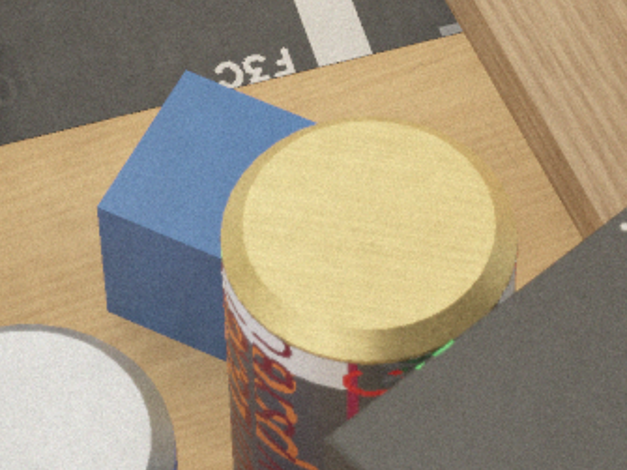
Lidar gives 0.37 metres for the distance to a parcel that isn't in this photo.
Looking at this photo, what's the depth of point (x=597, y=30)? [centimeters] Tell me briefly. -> Close to 85.3 cm.
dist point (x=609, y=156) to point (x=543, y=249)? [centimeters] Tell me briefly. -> Just about 2.6 cm.
